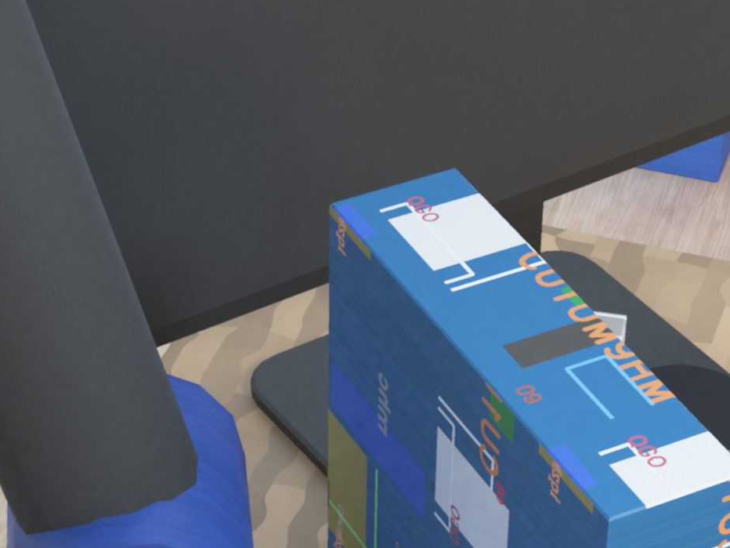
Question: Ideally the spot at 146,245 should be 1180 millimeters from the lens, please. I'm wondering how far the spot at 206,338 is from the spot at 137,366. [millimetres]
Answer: 496 millimeters

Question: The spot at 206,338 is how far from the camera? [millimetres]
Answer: 1448 millimeters

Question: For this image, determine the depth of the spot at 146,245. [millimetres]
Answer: 1208 millimeters

